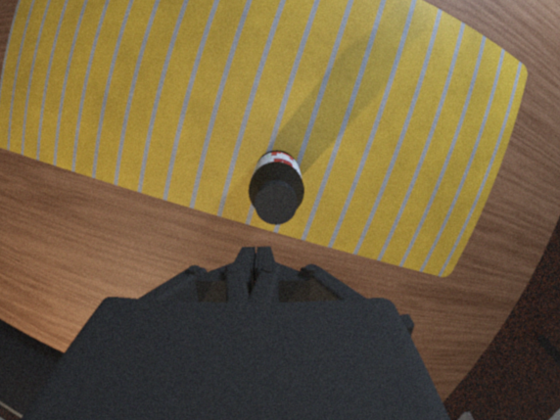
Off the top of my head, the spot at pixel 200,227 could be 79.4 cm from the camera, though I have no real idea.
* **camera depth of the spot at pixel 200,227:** 33.9 cm
